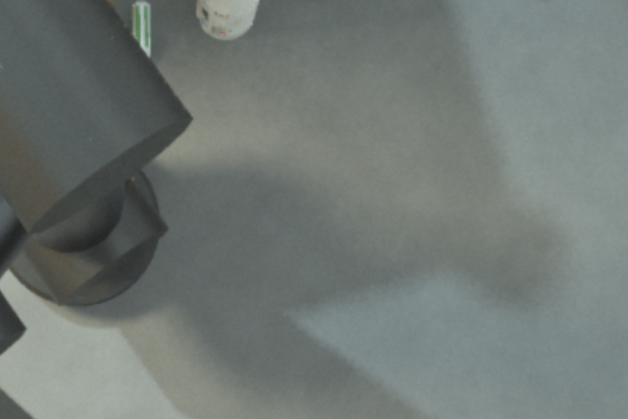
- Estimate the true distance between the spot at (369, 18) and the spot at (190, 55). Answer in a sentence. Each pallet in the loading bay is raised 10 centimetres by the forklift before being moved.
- A straight line from the spot at (369, 18) to the spot at (190, 55) would be 16 centimetres long.
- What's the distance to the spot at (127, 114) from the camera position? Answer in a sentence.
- The z-distance from the camera to the spot at (127, 114) is 95 centimetres.
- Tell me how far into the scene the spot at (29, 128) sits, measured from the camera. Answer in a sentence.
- The camera sees the spot at (29, 128) at a depth of 95 centimetres.
